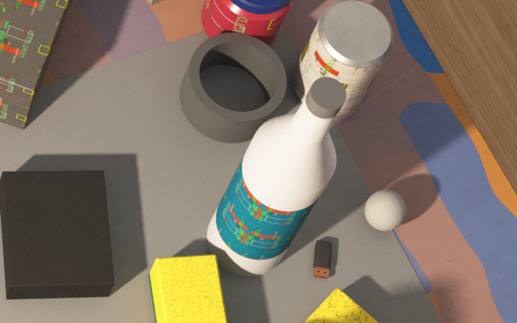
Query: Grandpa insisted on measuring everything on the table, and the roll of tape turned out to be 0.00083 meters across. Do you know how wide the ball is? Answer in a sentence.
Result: I'd say 0.04 meters.
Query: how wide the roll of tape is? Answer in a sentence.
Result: I think there's been a mix-up: it looks like 0.09 meters, not 0.00083 meters.
